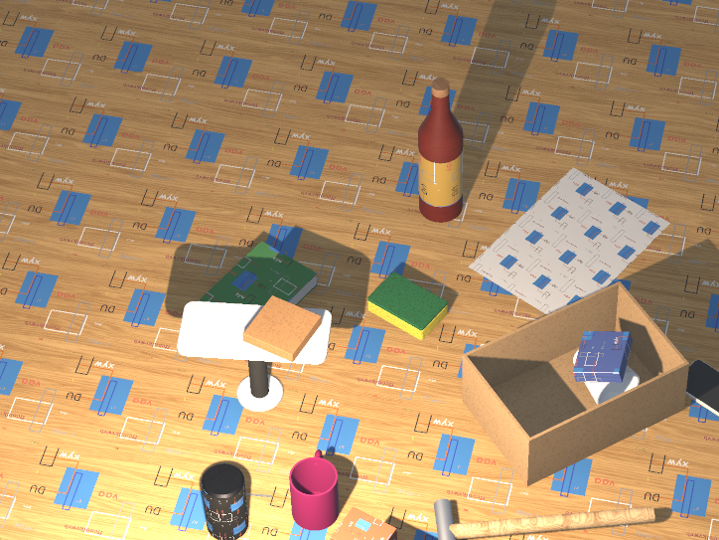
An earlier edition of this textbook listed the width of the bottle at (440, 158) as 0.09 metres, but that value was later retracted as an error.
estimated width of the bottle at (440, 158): 0.07 metres
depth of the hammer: 3.98 metres
